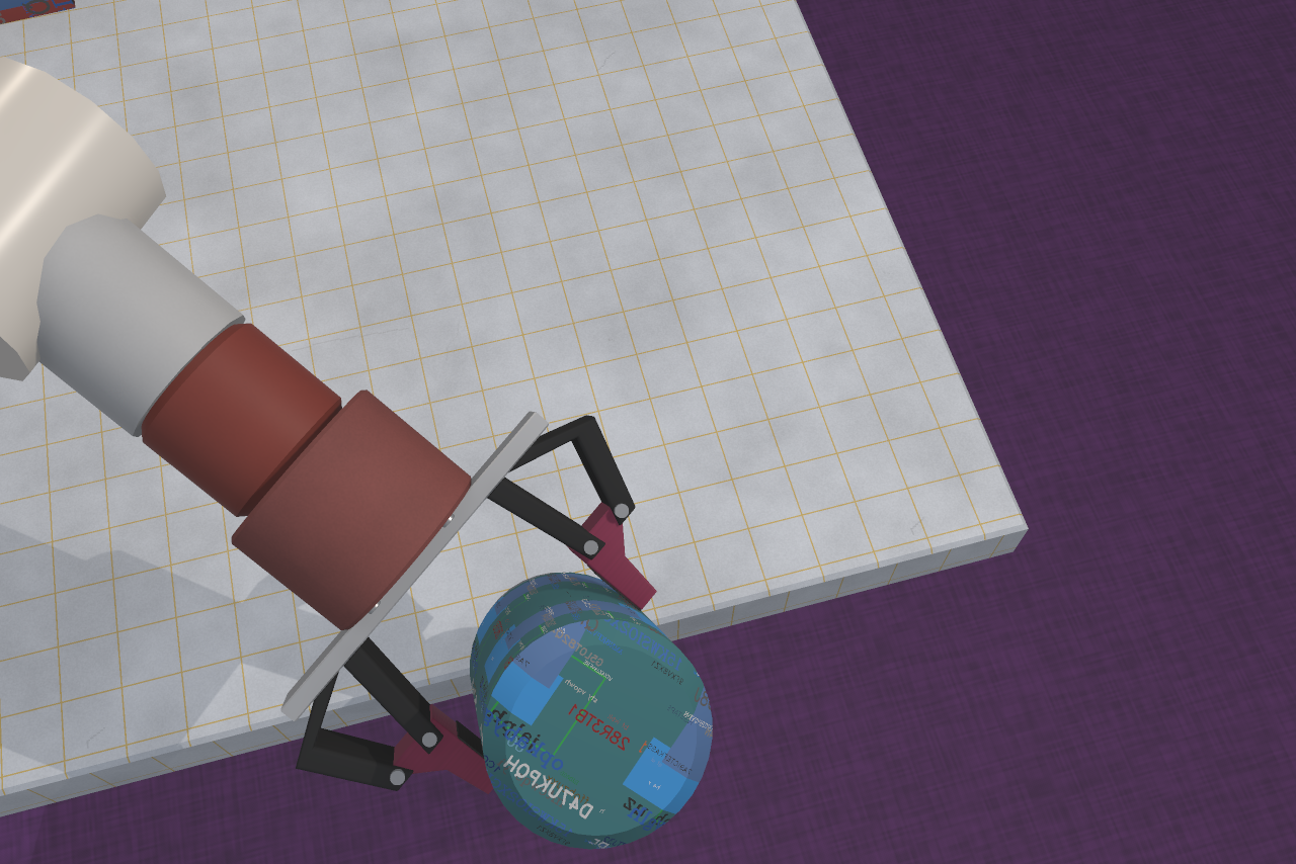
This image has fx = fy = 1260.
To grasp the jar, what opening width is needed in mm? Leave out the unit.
64
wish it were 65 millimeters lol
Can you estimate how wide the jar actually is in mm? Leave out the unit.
64
